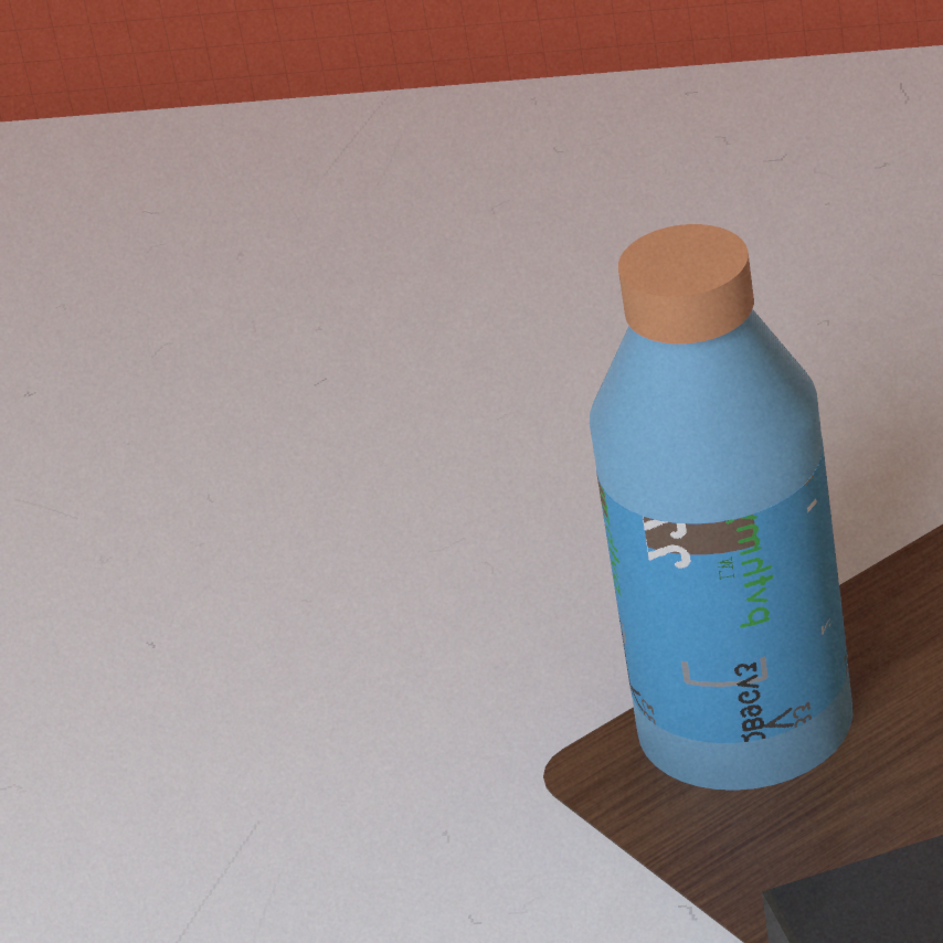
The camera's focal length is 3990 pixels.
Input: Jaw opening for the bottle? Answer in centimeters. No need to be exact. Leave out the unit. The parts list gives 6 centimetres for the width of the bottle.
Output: 6
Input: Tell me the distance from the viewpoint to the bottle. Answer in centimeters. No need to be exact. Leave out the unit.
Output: 104
